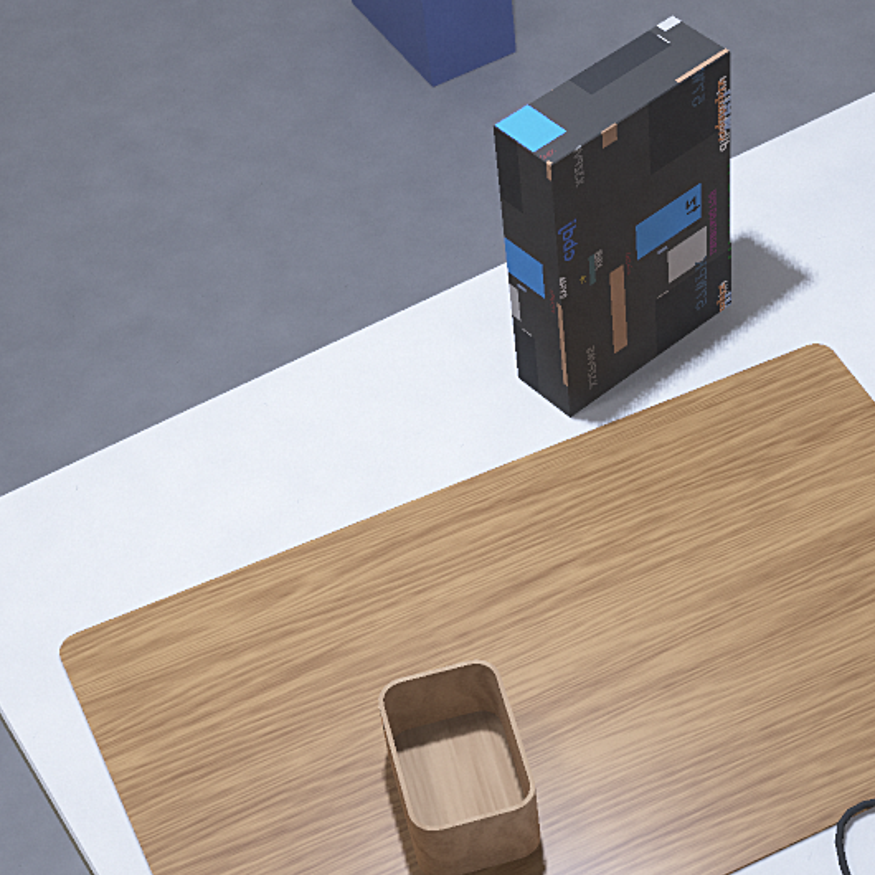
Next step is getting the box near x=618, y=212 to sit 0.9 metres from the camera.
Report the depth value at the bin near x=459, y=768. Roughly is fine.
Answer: roughly 1.4 metres
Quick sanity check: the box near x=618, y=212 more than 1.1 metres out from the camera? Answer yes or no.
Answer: yes
